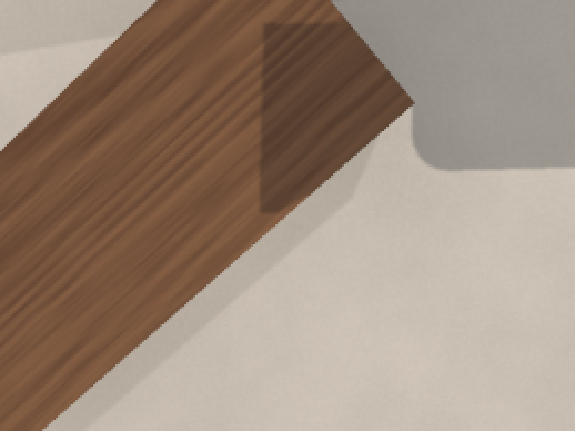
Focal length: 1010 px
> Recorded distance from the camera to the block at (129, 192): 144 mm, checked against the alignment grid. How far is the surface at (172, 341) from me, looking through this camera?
approx. 167 mm
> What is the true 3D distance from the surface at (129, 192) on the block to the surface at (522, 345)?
approx. 71 mm
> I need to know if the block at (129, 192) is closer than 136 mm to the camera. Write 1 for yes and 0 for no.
0
